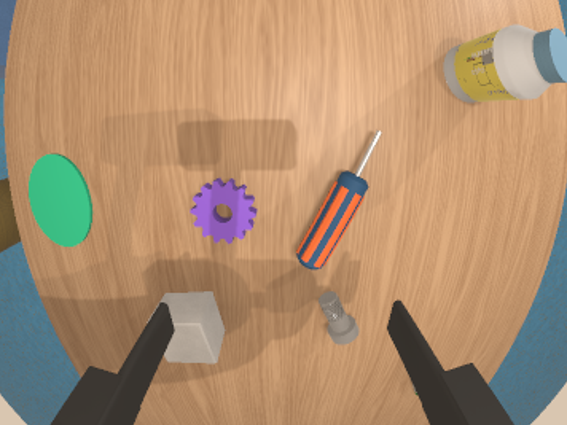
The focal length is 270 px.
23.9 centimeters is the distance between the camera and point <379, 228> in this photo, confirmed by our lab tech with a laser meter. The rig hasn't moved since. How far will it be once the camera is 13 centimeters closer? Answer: 10.9 centimeters
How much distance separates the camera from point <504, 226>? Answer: Roughly 24.5 centimeters
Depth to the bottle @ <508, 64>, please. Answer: Roughly 11.8 centimeters
